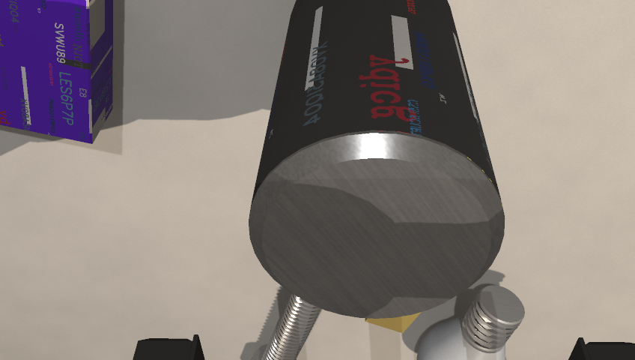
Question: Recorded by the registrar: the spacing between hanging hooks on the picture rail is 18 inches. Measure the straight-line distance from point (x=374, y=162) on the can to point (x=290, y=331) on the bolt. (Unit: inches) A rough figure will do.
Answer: ~9 inches

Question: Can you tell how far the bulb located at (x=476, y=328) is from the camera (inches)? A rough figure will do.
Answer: ~12 inches

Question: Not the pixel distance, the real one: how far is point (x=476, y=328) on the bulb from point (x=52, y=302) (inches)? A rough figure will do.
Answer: ~10 inches

